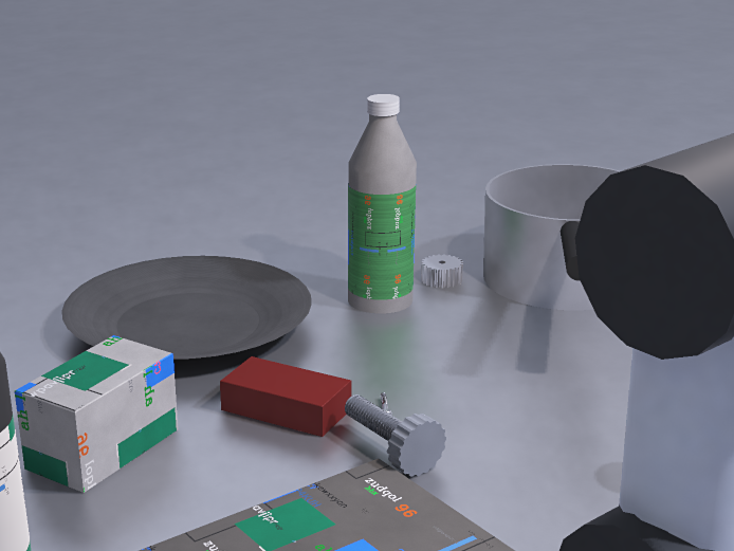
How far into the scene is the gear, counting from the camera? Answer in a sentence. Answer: The camera is 133.6 cm from the gear.
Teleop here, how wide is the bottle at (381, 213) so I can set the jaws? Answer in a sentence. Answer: It's about 6.4 cm across.
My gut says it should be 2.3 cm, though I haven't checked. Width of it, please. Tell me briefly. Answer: Probably around 6.4 cm.
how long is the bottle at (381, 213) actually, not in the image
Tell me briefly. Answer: Roughly 21.4 cm.
